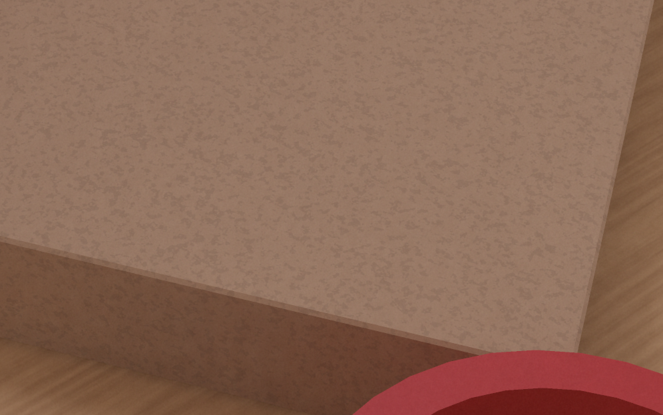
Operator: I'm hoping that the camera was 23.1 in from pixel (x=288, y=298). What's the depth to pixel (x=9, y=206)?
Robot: 13.8 in
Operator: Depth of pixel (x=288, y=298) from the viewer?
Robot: 13.3 in
